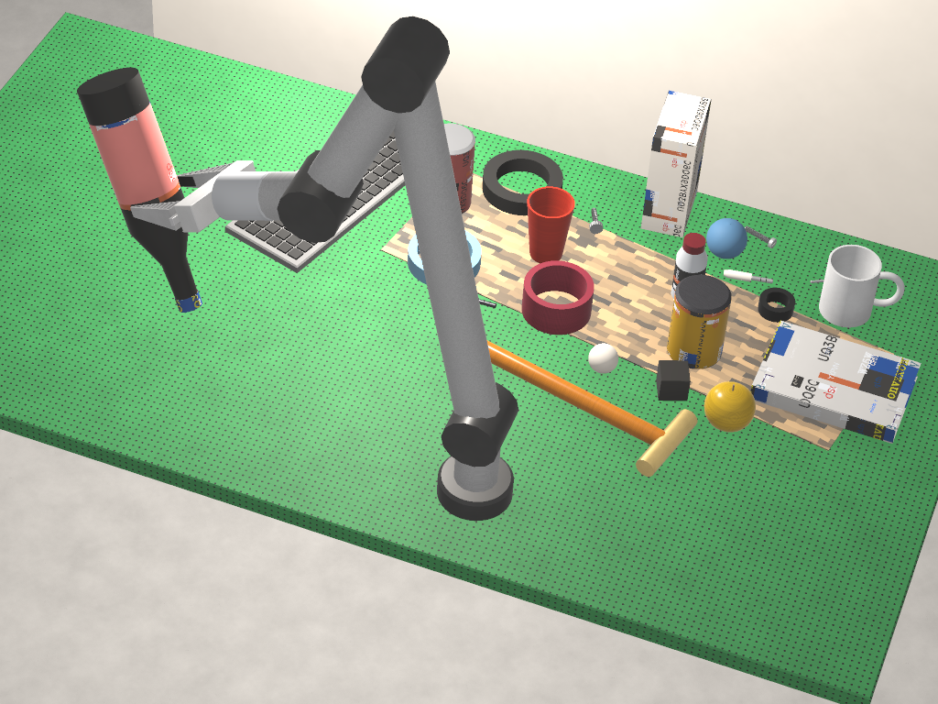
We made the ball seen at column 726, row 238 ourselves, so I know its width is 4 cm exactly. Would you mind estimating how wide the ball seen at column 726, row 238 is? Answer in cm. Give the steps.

Real size = 4.0 cm (your figure)
There's nothing to calculate: the width is 4.0 cm.
